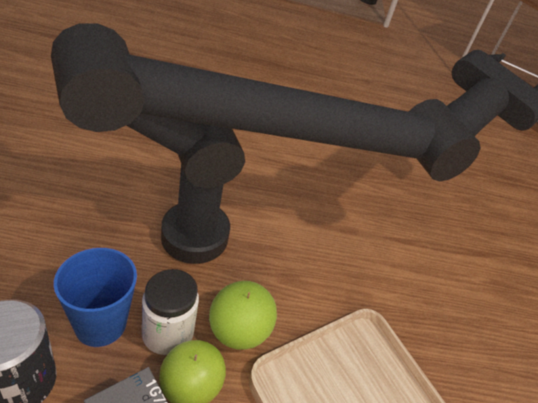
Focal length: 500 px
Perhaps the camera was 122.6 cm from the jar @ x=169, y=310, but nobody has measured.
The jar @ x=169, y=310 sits 52.8 cm from the camera.
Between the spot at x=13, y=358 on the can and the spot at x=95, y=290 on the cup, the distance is 15.1 cm.
